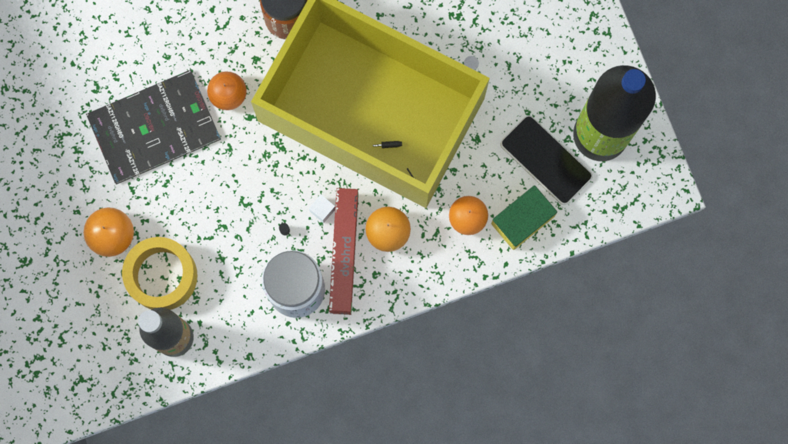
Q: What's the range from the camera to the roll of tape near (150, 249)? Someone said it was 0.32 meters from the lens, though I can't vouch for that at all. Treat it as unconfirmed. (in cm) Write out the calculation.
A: Real span ≈ 11.5 cm
Edges: (133, 247), (186, 300)
Span in the image = √((186 − 133)² + (300 − 247)²) = 75 px
Focal length ≈ 1420 px
Distance from the camera = focal length × real span / span in the image = 1420 × 11.5 / 75 = 217.7 cm
